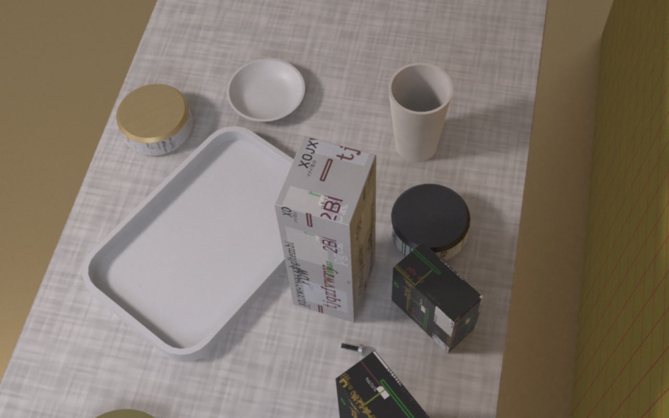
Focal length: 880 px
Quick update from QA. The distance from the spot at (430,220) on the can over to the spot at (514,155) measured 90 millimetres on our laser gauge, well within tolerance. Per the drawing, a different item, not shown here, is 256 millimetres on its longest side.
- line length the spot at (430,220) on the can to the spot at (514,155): 90 millimetres
